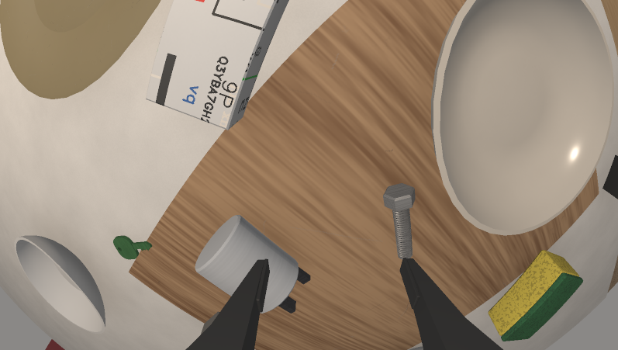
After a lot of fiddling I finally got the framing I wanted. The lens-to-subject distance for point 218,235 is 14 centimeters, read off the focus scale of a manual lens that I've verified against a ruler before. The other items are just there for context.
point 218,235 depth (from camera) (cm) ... 14
